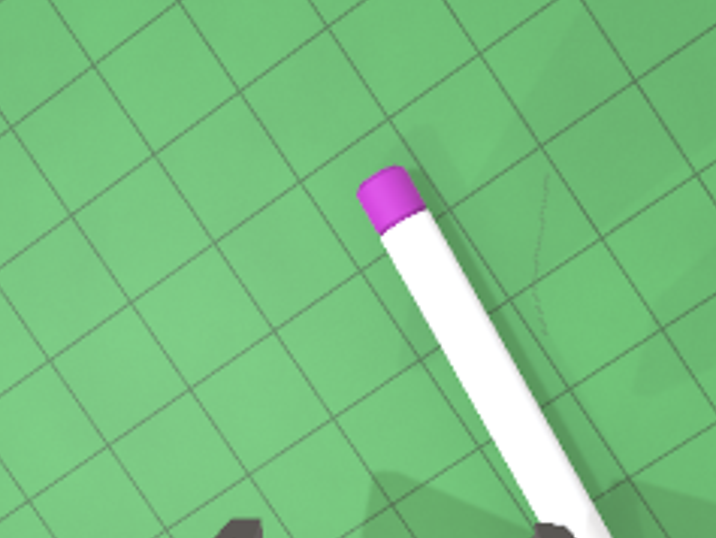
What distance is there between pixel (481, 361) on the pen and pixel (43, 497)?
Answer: About 0.092 m
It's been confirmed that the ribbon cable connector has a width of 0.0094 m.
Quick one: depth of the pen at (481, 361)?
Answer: About 0.128 m
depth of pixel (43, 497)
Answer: About 0.148 m
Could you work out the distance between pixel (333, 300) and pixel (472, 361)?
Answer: About 0.03 m
